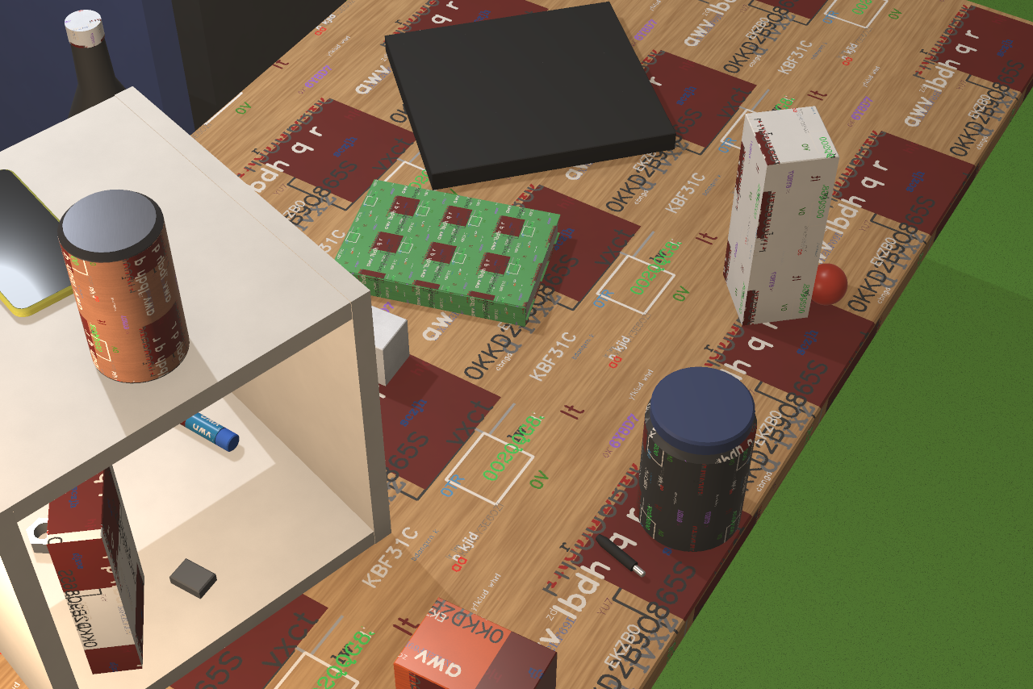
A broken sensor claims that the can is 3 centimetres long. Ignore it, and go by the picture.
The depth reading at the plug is 134 centimetres.
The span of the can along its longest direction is 13 centimetres.
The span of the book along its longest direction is 20 centimetres.
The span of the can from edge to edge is 6 centimetres.
